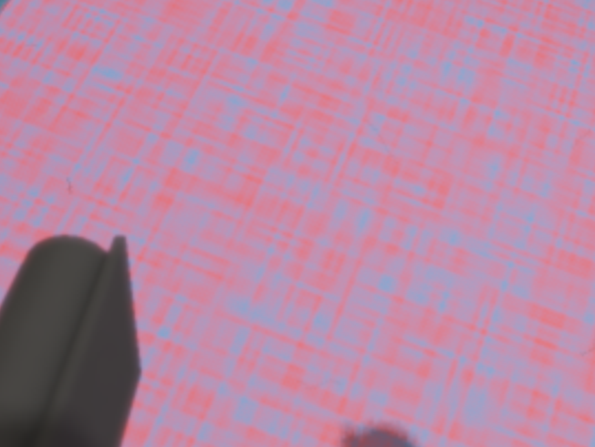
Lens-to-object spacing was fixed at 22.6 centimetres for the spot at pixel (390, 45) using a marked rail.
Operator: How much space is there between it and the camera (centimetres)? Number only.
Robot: 22.6
